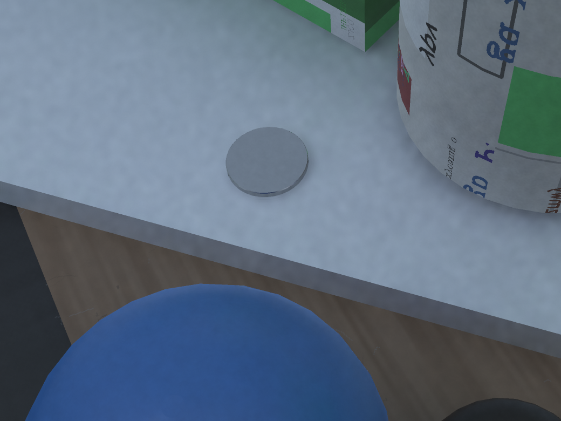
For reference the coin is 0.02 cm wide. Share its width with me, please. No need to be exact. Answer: 0.02 cm can't be right. It looks like about 0.02 m.
